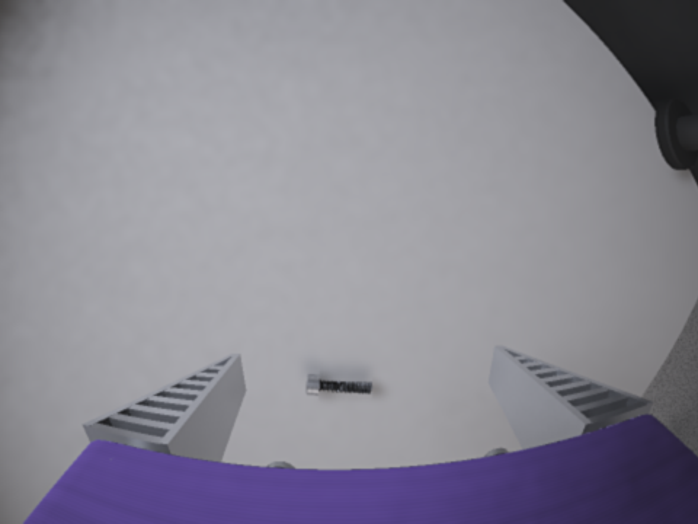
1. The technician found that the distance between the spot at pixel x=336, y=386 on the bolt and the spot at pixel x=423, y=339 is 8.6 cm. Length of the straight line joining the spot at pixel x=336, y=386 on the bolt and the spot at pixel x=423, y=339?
8.6 cm
